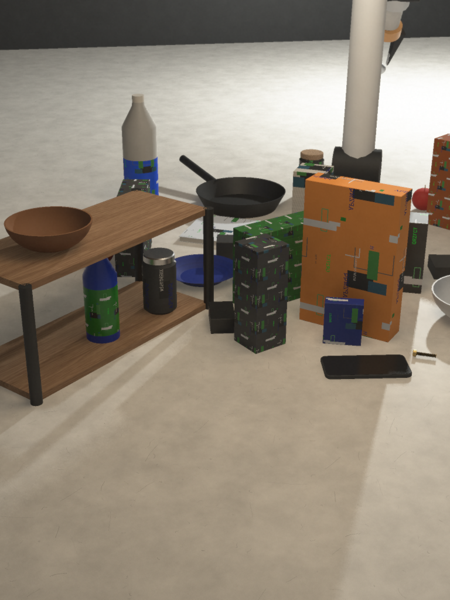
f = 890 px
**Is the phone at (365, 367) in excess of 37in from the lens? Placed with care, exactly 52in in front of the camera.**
Yes.

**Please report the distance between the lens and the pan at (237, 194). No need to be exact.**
81in.

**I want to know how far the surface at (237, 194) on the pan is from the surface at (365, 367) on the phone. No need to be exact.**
33in.

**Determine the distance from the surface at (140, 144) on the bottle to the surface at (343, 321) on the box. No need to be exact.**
27in.

